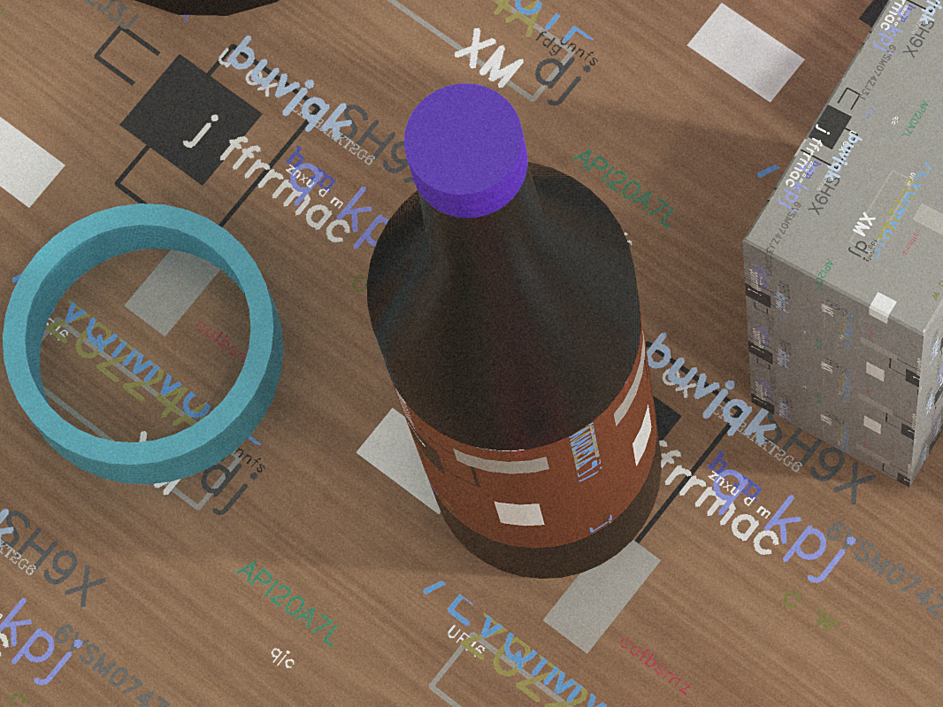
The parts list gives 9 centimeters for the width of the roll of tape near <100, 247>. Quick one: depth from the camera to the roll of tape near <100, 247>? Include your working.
Actual size ≈ 9.0 cm, as given
Opposite edges: (33, 421), (256, 265)
Apparent size = √((256 - 33)² + (421 - 265)²) = 272 px
Focal length ≈ 3620 px
Depth = focal length × actual size / apparent size = 3620 × 9.0 / 272 = 119.8 cm
